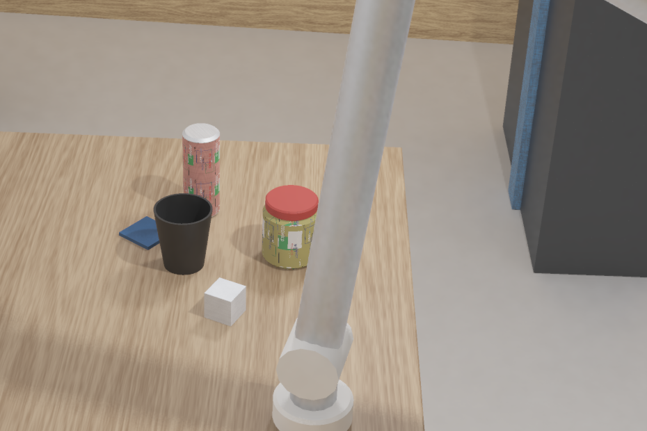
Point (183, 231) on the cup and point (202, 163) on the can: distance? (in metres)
0.15
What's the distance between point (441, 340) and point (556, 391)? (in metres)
0.29
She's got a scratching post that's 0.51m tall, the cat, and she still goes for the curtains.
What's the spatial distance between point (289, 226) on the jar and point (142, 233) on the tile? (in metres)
0.23
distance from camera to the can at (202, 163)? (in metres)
1.92
